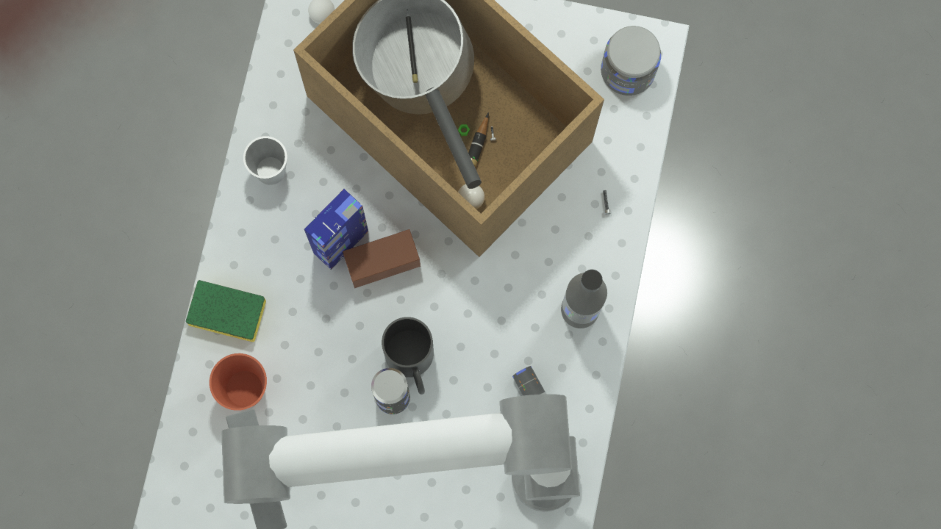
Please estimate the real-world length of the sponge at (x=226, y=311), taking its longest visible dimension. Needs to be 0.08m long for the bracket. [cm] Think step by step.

Depth ~ 252.0 cm
Edges: (191, 302), (260, 319)
Size in pixels = sqrt((260 - 191)**2 + (319 - 302)**2) = 71 px
Focal length ~ 1650 px
Physical size = depth * size in pixels / focal length = 252.0 * 71 / 1650 = 10.8 cm
